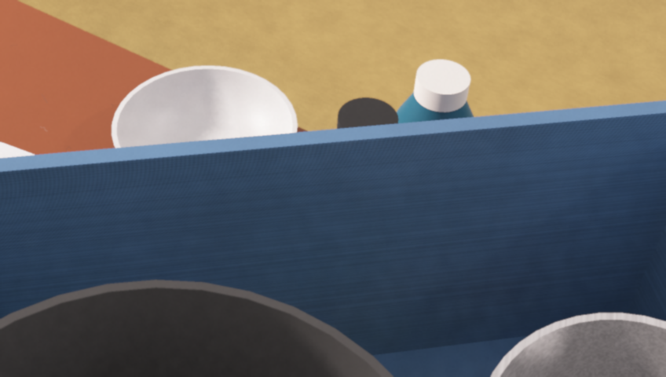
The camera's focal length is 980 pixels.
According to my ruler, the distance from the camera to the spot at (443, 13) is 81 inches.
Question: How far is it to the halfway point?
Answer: 40.5 inches.

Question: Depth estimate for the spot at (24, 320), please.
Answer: Approximately 12.5 inches.

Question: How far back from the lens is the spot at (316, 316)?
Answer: Approximately 21.9 inches.

